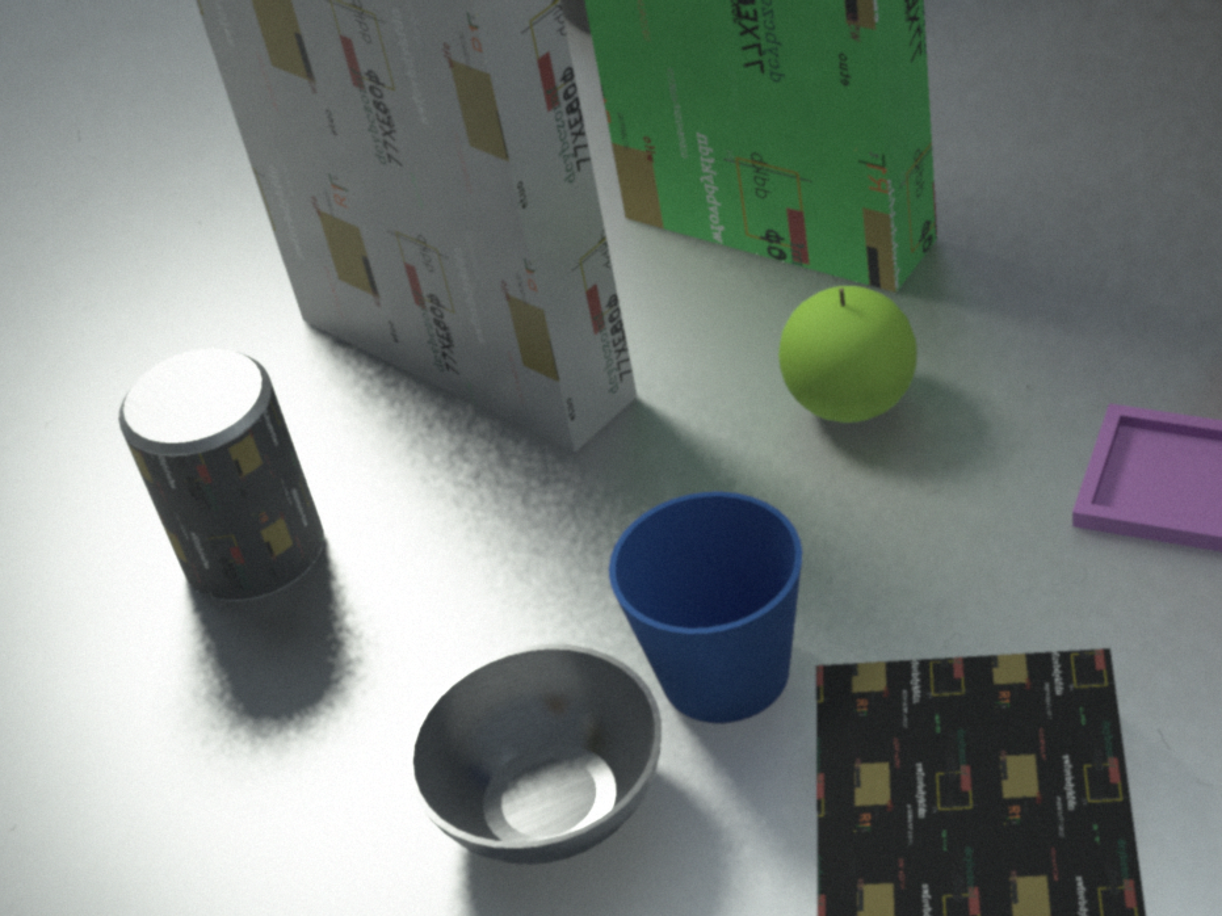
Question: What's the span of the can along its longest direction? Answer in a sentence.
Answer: The span of the can along its longest direction is 0.126 meters.

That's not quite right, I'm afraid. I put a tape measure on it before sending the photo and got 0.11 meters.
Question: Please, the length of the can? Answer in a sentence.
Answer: Along its longest axis, the can measures 0.11 meters.

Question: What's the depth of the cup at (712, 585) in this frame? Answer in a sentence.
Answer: In camera coordinates, the cup at (712, 585) has a depth of 0.885 meters.

